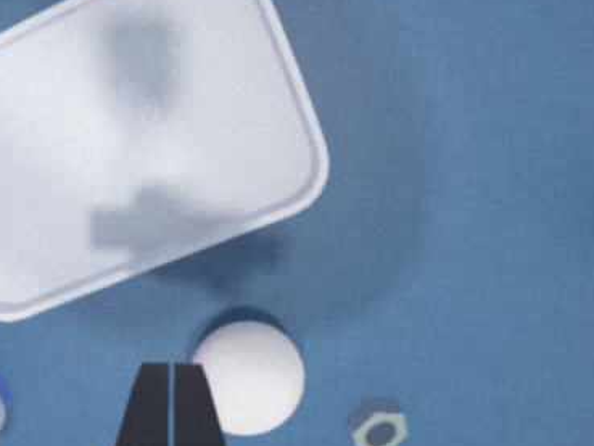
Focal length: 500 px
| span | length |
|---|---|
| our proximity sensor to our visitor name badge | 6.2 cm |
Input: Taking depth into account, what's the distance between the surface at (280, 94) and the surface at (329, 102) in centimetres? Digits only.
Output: 2.5
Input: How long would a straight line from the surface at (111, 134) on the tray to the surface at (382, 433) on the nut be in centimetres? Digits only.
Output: 23.6
